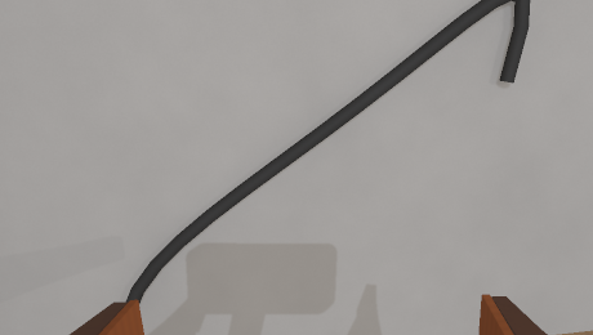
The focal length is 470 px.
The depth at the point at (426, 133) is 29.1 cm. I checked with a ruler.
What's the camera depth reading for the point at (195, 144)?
30.1 cm.
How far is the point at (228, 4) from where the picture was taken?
28.1 cm.
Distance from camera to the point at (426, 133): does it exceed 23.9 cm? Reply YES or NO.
YES.
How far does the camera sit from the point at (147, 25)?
28.6 cm.
